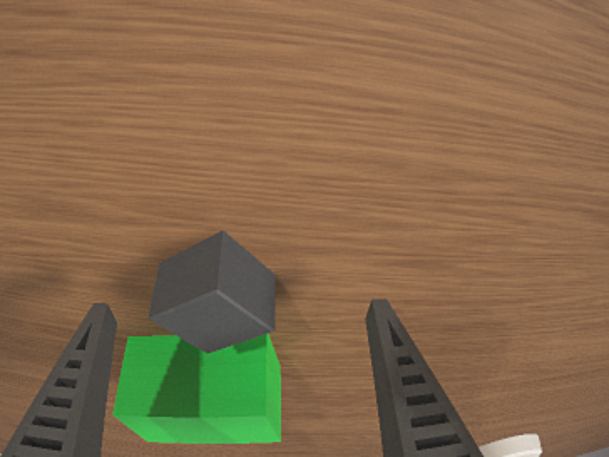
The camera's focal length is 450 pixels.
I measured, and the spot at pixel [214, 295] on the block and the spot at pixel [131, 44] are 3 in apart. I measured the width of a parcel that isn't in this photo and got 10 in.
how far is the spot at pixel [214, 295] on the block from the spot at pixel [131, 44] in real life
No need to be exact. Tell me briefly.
Straight line: 3 in.
